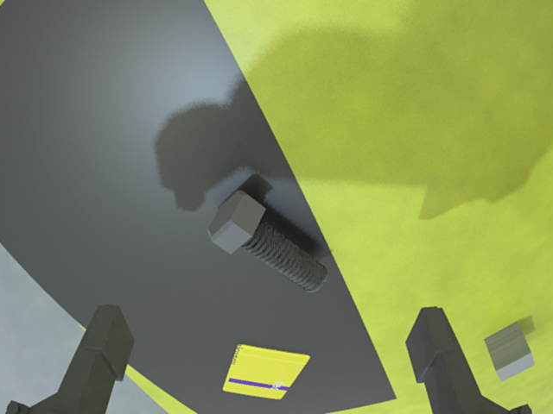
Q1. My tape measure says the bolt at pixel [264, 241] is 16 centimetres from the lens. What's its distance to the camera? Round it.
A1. 16 centimetres

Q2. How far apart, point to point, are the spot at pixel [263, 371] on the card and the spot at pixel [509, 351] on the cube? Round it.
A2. 20 centimetres

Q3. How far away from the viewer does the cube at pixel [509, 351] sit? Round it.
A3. 22 centimetres

